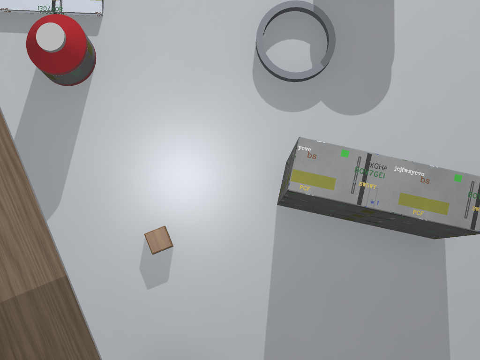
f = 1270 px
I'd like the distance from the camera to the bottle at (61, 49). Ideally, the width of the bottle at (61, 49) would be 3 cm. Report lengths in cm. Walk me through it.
True span ≈ 6.3 cm
Opposite edges: (41, 70), (82, 29)
Span in the image = √((82 - 41)² + (70 - 29)²) = 58 px
Depth = focal length × true span / span in the image = 1270 × 6.3 / 58 = 137.9 cm
